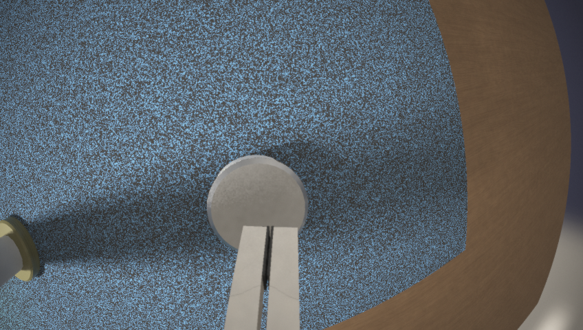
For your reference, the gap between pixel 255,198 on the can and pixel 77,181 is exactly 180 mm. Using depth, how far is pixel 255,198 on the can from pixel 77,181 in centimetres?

18 centimeters.

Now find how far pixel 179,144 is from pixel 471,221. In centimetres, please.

About 152.2 centimeters.

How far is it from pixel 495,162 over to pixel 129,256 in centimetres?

About 170.7 centimeters.

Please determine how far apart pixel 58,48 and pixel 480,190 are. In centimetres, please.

About 168.6 centimeters.

